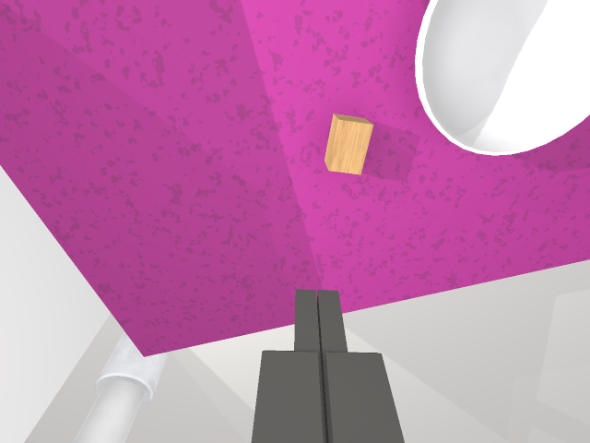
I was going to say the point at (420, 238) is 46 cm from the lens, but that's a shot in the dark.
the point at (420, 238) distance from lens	39.7 cm
